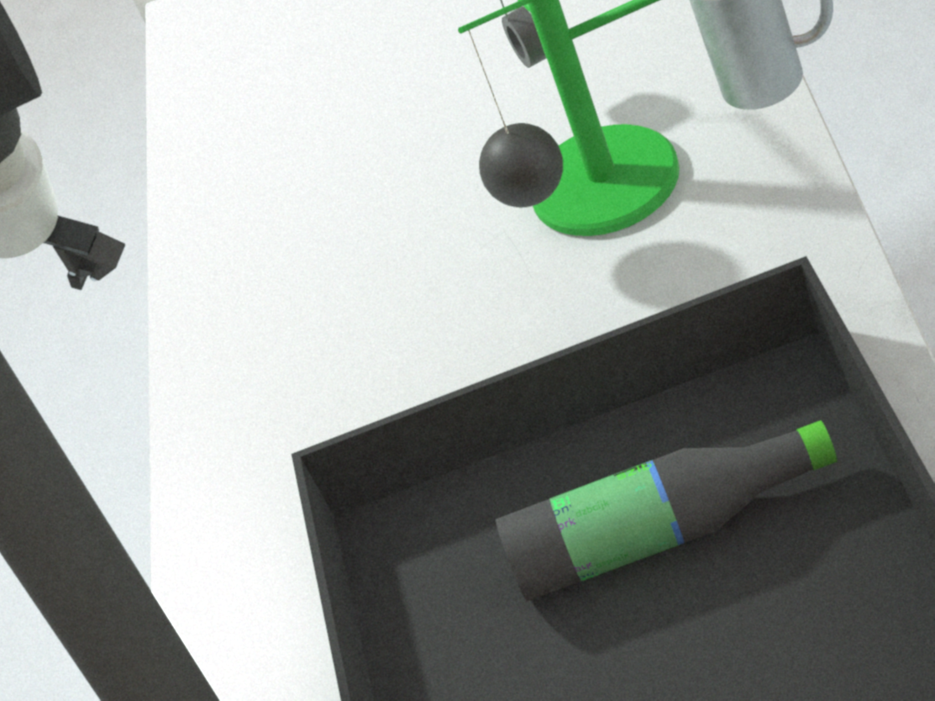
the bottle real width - 6 cm.
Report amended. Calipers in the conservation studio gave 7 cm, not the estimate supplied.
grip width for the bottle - 7 cm.
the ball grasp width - 8 cm.
